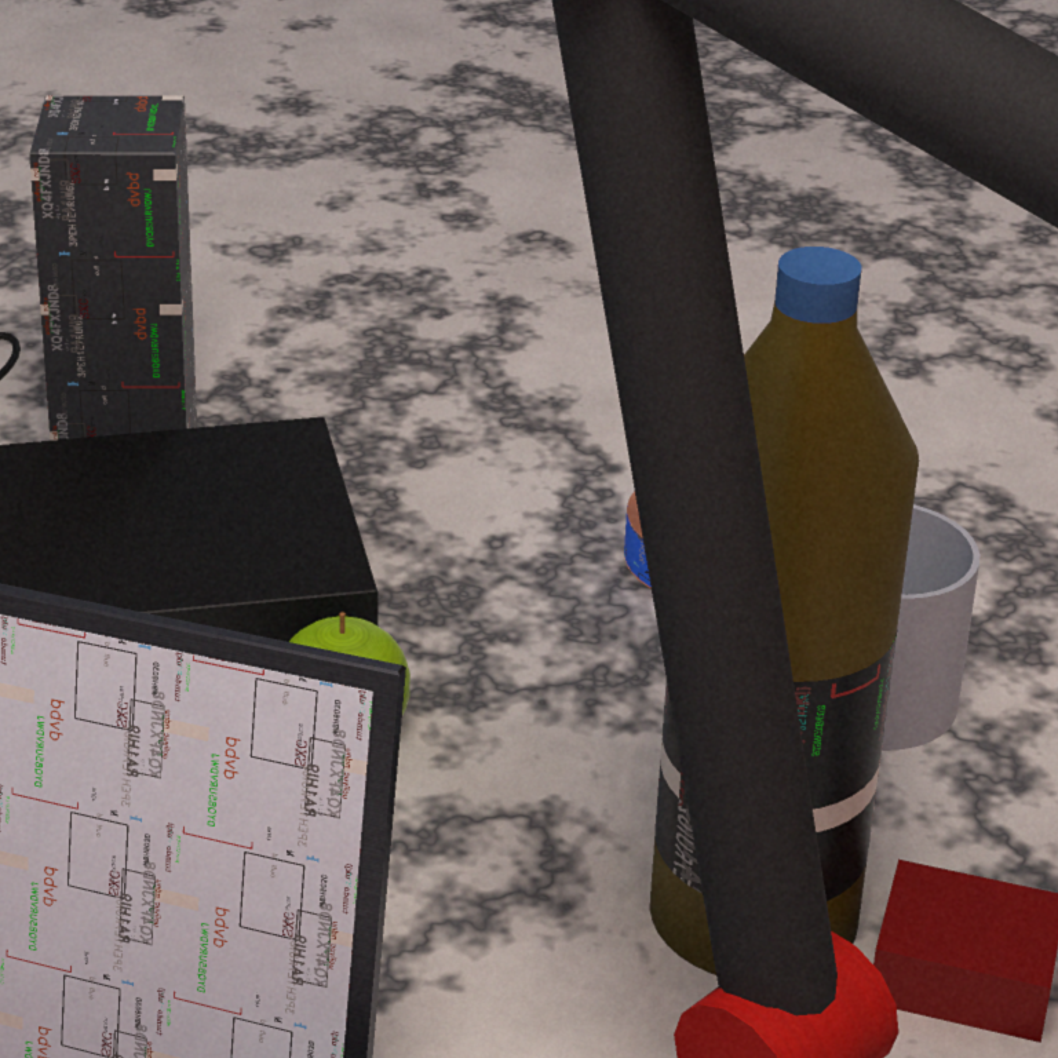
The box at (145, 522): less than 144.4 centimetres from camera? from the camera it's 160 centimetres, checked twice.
No
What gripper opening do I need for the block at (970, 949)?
Roughly 8.3 centimetres
